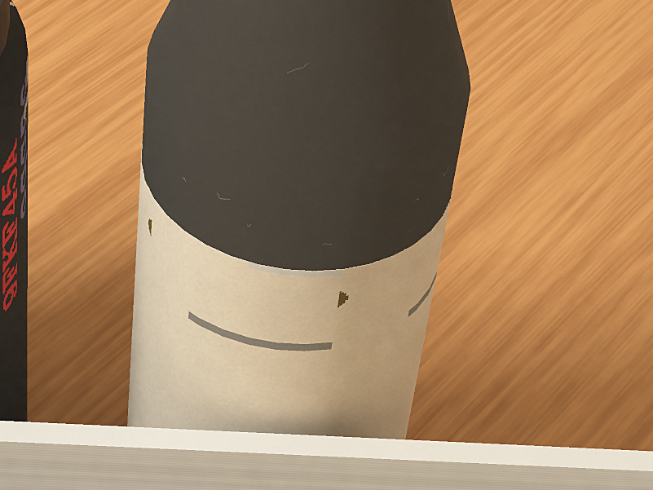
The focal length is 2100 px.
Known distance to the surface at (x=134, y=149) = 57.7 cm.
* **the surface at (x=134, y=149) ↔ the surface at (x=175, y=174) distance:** 19.9 cm.
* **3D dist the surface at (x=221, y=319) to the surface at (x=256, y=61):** 5.7 cm.
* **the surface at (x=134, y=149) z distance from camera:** 57.7 cm.
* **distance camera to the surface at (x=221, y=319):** 39.3 cm.
